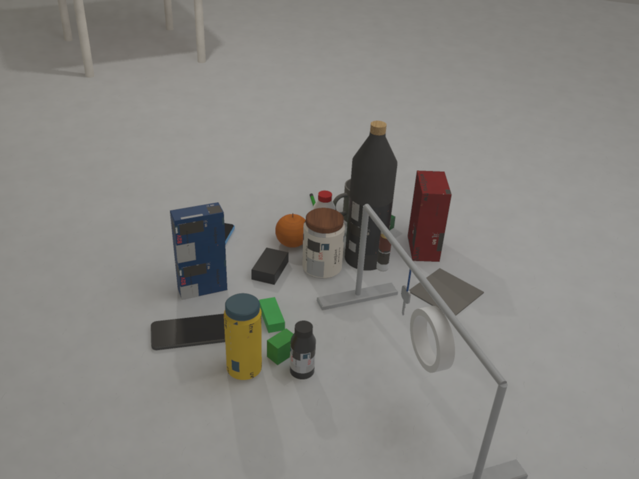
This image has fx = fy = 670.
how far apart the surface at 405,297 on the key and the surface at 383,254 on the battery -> 9.4 centimeters
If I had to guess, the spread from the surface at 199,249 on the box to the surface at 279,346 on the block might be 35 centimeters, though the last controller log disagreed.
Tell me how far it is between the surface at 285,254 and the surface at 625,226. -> 81.5 centimeters
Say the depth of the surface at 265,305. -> 125.9 centimeters
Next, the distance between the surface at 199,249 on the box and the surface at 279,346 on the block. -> 24.6 centimeters
